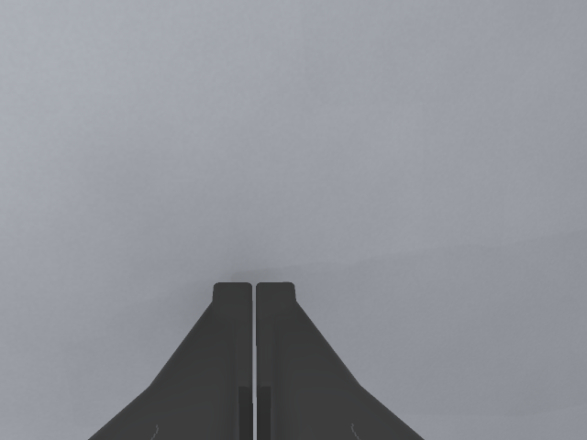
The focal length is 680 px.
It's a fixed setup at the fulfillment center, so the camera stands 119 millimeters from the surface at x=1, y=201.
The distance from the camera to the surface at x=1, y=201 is 119 millimeters.
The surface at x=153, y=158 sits 125 millimeters from the camera.
